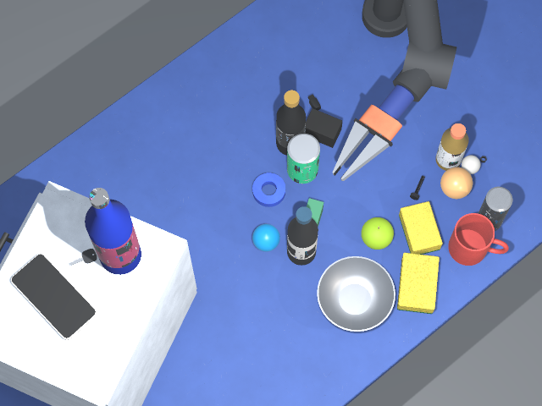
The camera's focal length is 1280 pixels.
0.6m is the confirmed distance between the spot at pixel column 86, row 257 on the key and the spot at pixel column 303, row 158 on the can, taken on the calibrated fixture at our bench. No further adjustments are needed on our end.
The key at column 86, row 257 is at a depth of 2.66m.
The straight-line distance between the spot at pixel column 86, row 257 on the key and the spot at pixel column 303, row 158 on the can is 0.6m.
